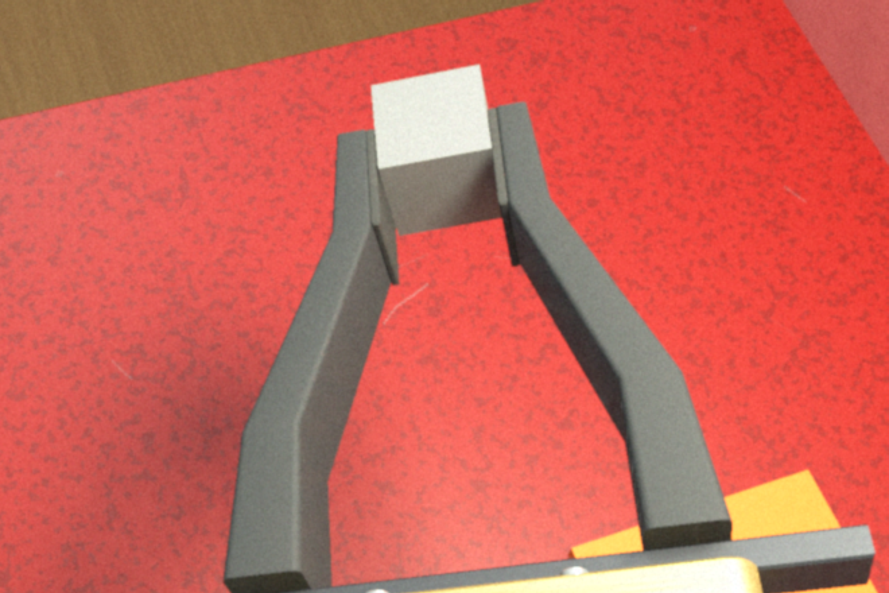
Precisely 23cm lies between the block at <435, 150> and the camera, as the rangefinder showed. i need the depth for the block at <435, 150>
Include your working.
Distance ~ 23.0 cm (as stated)
So the depth is 23.0 cm.
